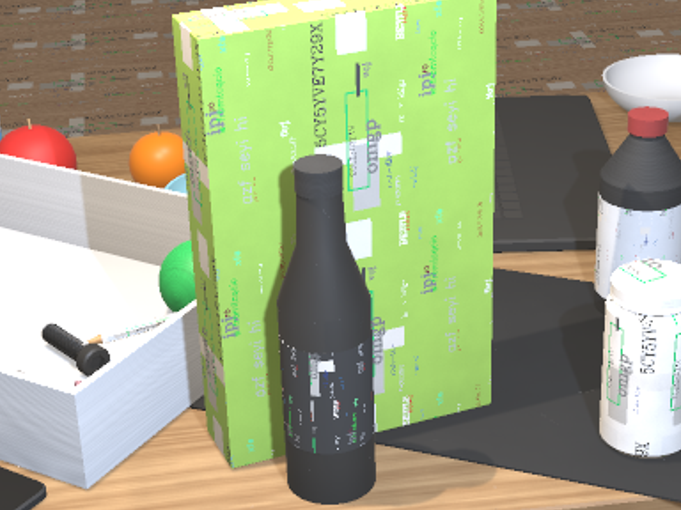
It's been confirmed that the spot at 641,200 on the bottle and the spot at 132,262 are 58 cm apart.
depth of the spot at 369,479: 135.2 cm
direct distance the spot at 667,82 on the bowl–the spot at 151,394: 106.5 cm
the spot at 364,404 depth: 131.4 cm
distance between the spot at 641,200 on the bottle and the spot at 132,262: 58 cm
